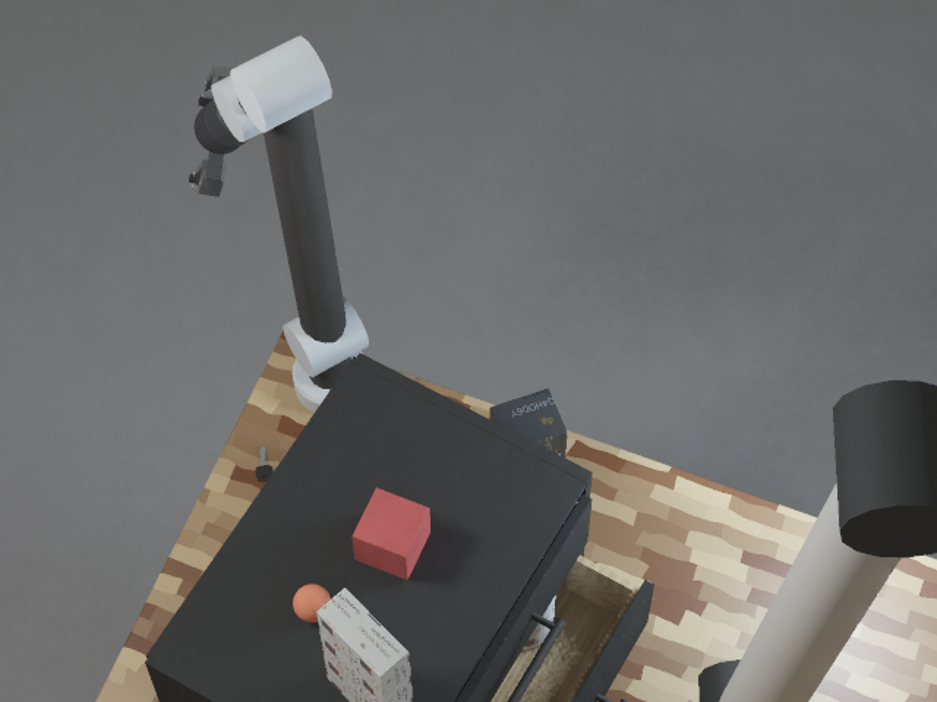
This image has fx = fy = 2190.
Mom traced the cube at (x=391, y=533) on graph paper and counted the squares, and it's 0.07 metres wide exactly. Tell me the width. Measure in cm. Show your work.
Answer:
Physical size = 7.0 cm (your figure)
No estimate is needed, so the answer is 7.0 cm.
